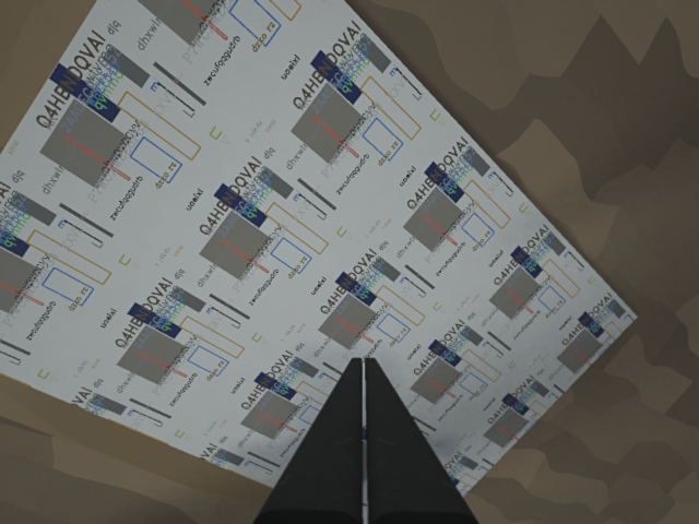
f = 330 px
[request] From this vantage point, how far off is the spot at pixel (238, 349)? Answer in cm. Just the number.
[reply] 16.2
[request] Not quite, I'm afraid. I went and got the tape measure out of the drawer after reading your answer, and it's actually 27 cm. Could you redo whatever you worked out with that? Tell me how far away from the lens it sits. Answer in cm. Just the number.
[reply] 27
